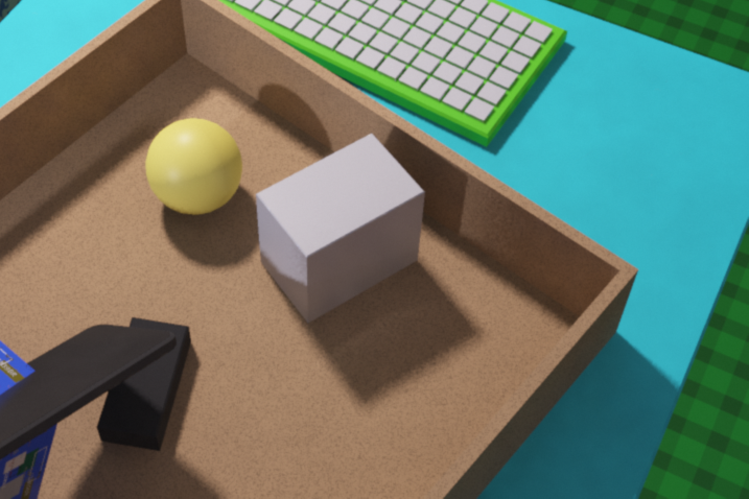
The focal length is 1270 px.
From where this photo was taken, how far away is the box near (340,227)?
79.8 centimetres
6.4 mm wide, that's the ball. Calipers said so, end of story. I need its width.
That 6.4 mm doesn't fit this picture. I'd estimate 6.4 centimetres.
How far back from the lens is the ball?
85.3 centimetres
